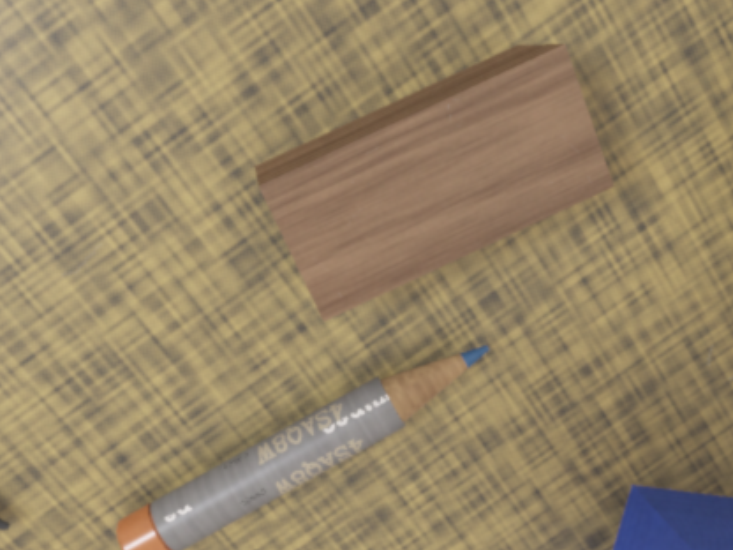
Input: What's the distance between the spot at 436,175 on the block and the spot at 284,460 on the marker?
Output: about 9.2 centimetres
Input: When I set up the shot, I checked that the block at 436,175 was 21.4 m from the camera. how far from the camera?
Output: 21.4 m can't be right. It looks like about 21.4 centimetres.
